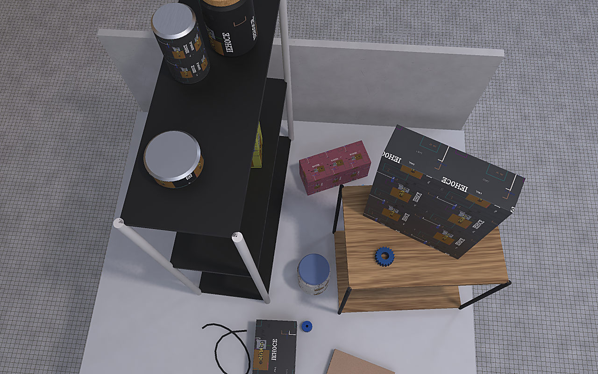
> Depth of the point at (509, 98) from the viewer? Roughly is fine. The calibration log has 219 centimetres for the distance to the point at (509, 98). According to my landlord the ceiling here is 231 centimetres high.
219 centimetres
